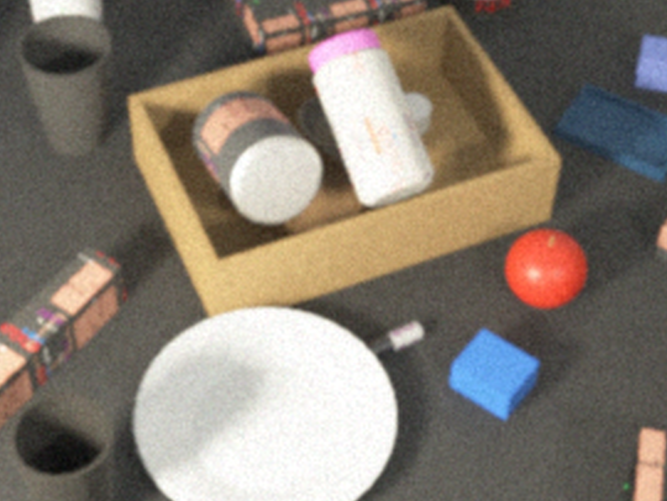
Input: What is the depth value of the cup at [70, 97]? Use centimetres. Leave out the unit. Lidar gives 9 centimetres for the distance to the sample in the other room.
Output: 127.5
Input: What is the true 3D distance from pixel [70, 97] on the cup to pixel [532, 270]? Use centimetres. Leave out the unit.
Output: 40.5
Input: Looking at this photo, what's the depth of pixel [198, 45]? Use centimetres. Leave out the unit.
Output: 143.4
